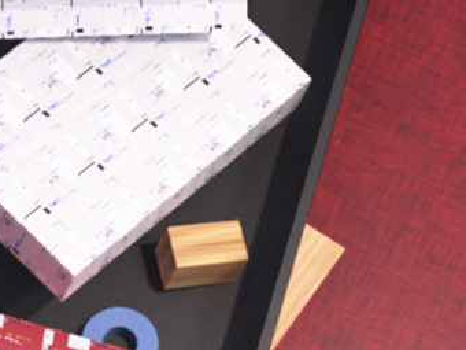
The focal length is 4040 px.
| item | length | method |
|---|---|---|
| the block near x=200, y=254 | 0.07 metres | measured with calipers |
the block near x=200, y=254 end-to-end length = 0.07 metres
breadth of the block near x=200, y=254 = 0.05 metres
